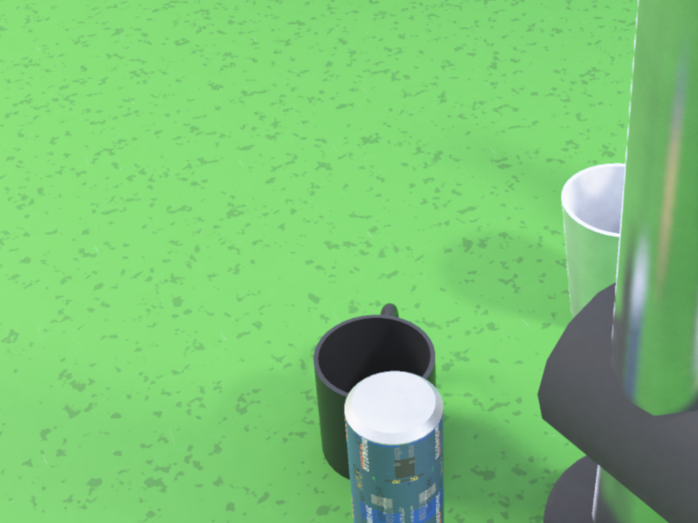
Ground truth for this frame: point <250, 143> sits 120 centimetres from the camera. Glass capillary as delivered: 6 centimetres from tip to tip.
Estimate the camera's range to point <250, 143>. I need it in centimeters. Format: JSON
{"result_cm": 120}
